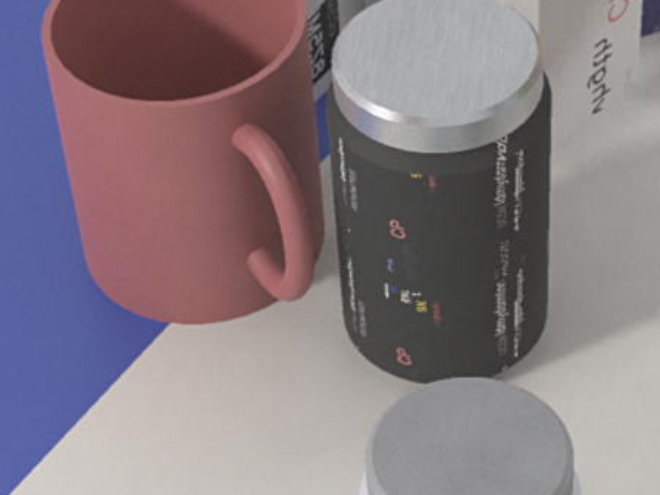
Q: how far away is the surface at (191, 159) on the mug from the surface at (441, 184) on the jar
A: I'd say 9.4 centimeters.
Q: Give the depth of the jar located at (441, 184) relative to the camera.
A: Maybe 66.8 centimeters.
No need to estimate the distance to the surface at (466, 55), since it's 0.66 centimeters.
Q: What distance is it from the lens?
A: It looks closer to 67.5 centimeters, so I'd double-check that 0.66 centimeters.
